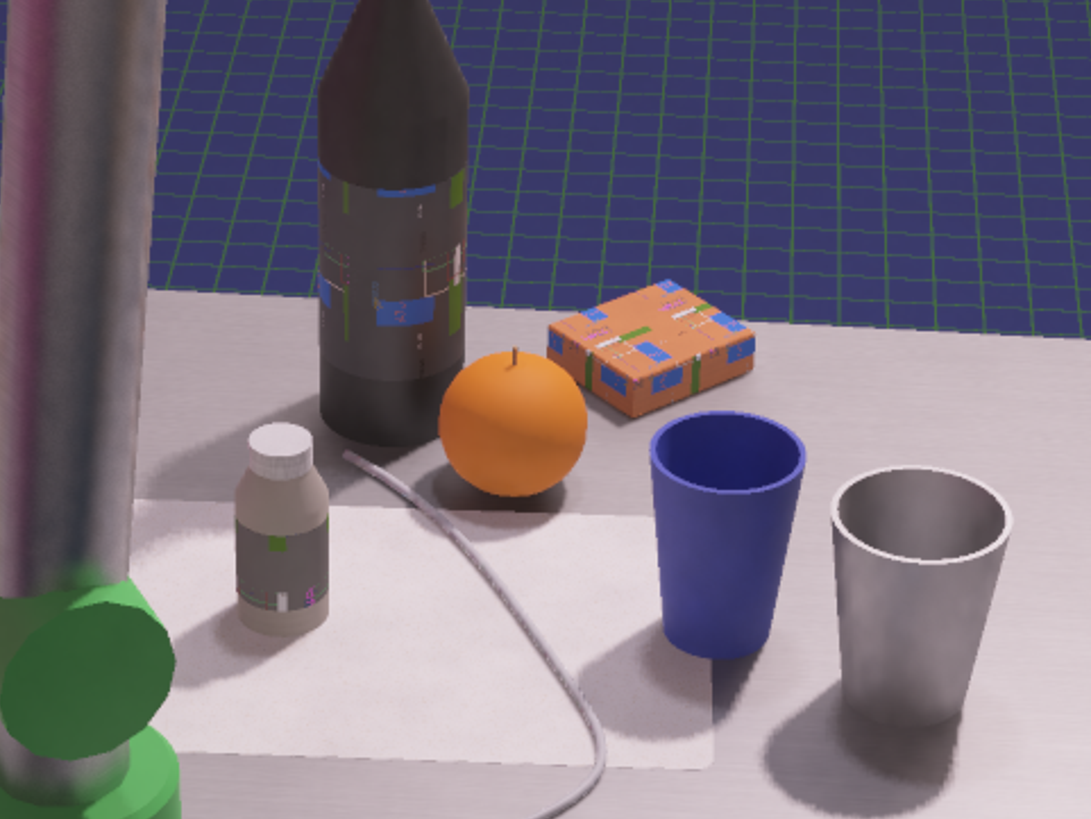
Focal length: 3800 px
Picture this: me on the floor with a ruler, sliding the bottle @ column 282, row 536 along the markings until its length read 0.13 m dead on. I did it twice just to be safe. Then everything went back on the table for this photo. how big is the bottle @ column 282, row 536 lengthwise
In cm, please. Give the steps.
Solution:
Real size ≈ 13.0 cm (given)
Answer: 13.0 cm
